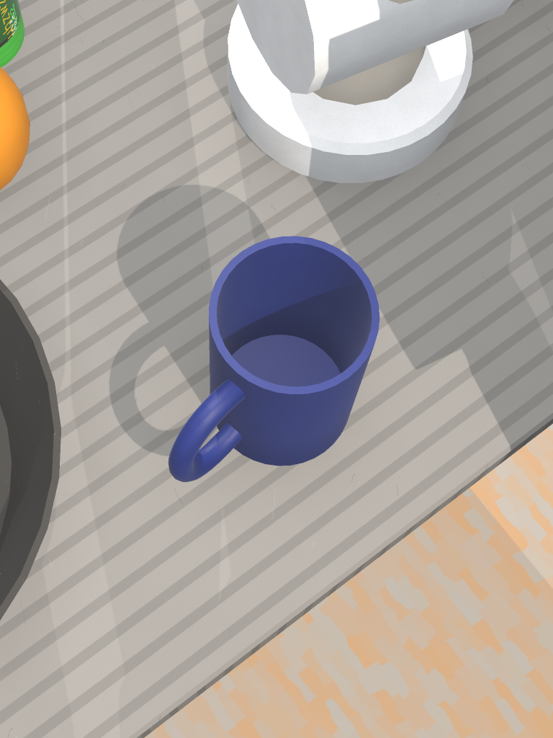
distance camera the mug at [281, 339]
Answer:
54.2 cm.
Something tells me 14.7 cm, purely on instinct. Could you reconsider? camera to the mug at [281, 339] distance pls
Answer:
54.2 cm.
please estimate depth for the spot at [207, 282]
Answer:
55.4 cm.
